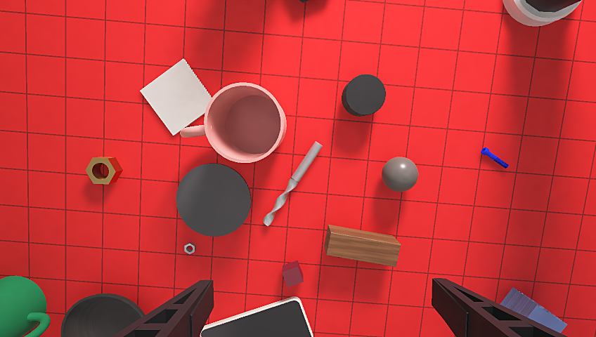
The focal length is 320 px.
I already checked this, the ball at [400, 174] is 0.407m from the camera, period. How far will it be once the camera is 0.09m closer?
0.317m

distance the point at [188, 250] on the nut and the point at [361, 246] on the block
~0.244m

